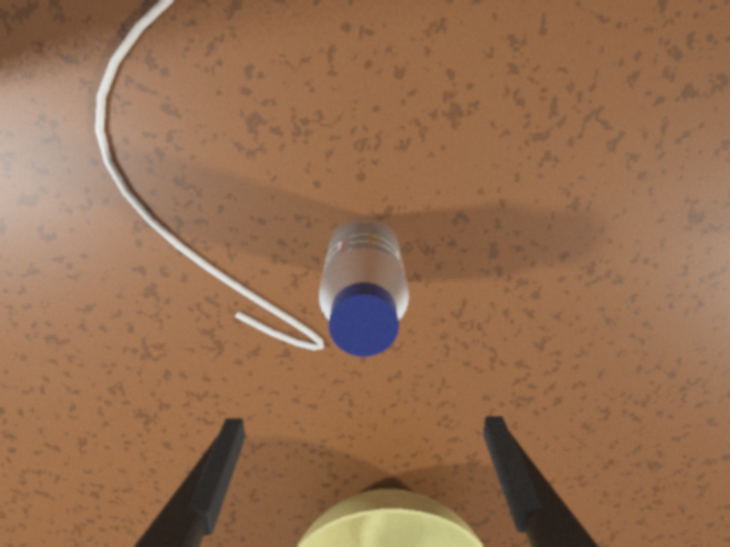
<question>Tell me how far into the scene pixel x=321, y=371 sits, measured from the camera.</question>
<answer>about 315 millimetres</answer>
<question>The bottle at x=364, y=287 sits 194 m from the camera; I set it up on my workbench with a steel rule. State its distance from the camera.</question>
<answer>Roughly 194 millimetres. The 194 m figure must have the wrong number or unit.</answer>
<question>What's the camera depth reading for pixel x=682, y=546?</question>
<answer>about 383 millimetres</answer>
